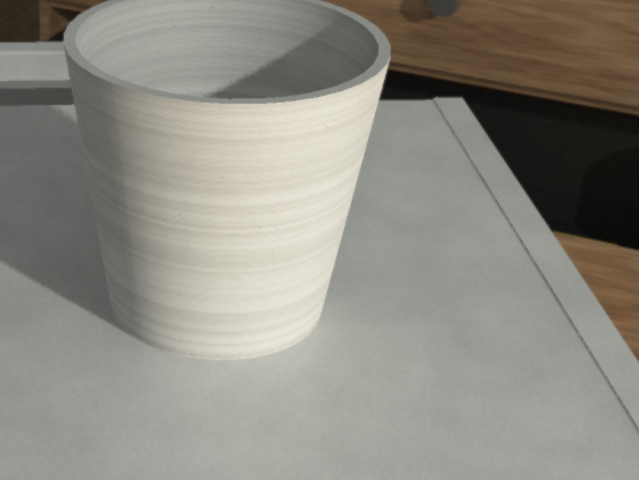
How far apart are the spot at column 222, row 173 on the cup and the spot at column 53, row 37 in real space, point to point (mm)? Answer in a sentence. My estimate is 1083 mm.
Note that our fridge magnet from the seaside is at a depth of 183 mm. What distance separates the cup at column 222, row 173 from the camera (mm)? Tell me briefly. About 342 mm.
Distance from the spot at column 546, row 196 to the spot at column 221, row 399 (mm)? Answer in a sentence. They're about 1025 mm apart.
